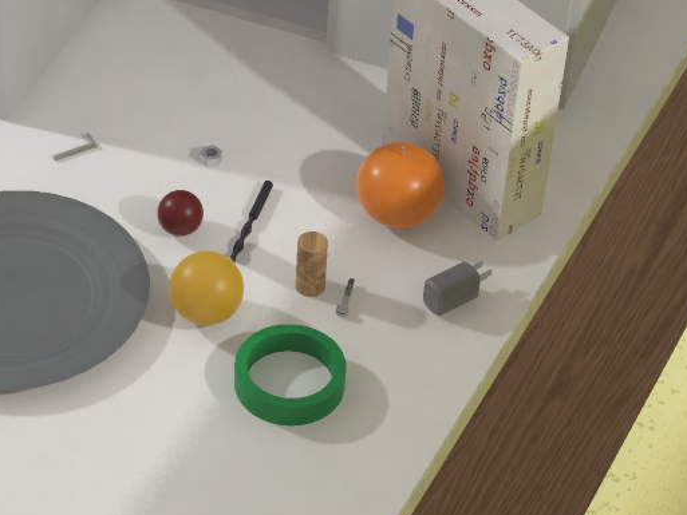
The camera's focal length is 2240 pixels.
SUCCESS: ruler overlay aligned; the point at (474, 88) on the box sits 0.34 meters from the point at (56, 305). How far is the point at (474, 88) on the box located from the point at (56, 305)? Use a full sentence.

Measured point to point, the point at (474, 88) on the box and the point at (56, 305) are 0.34 meters apart.

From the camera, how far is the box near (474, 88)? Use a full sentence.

The camera sees the box near (474, 88) at a depth of 1.62 meters.

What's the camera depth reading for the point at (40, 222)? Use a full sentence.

The point at (40, 222) has a depth from the camera of 1.67 meters.

